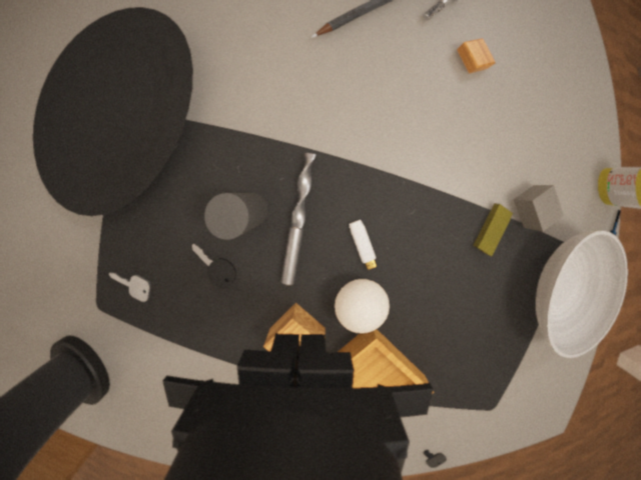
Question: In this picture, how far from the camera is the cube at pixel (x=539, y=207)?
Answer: Approximately 8.5 in.

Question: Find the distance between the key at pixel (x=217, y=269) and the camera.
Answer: Approximately 9.9 in.

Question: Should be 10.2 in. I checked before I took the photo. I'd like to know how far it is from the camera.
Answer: 10.2 in.

